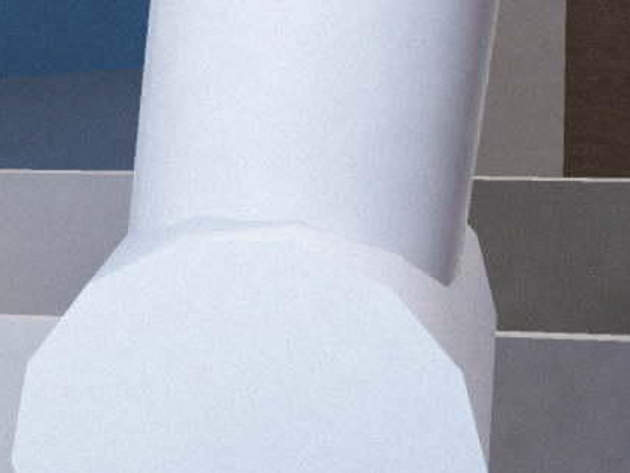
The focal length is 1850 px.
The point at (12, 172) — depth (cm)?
Approximately 74.7 centimetres.

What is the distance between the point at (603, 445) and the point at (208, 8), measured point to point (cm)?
They're about 24.1 centimetres apart.

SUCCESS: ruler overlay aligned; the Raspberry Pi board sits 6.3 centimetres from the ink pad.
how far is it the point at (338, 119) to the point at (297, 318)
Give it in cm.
About 3.8 centimetres.

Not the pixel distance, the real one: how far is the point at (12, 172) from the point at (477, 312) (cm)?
Straight line: 39.3 centimetres.

